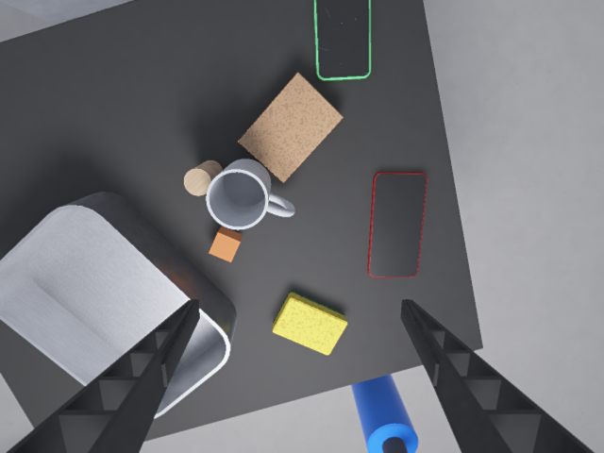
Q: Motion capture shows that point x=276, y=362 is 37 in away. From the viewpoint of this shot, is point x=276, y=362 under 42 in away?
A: Yes
